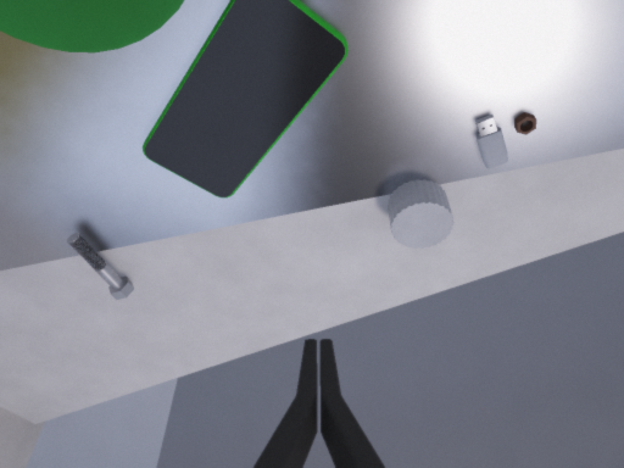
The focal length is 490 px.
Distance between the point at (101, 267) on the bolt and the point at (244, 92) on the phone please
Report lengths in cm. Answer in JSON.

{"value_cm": 21.7}

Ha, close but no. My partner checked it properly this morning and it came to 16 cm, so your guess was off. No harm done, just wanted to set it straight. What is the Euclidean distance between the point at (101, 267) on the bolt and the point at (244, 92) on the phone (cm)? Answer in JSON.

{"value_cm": 16}

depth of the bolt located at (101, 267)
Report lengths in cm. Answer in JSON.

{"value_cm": 32}

